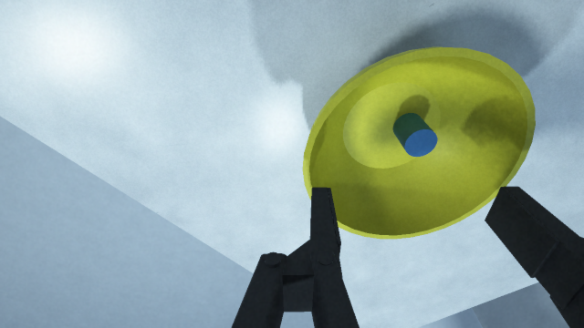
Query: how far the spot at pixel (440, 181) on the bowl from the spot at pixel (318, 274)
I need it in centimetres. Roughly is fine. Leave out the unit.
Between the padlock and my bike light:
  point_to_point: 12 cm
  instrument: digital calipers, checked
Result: 11
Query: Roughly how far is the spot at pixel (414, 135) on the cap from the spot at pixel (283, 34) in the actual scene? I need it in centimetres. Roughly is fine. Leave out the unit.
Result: 8
